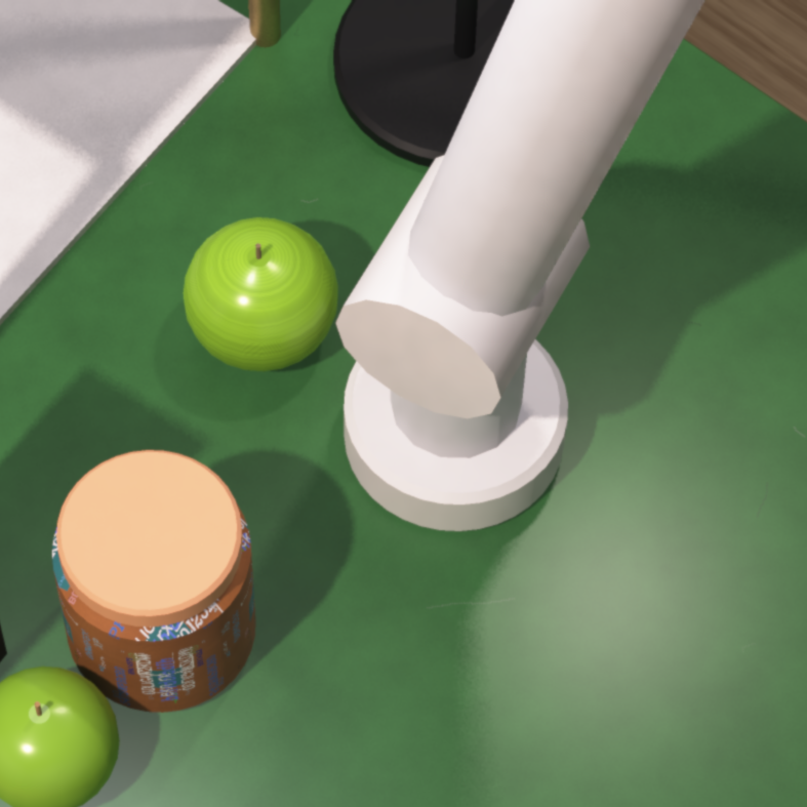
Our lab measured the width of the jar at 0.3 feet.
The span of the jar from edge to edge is 0.3 feet.
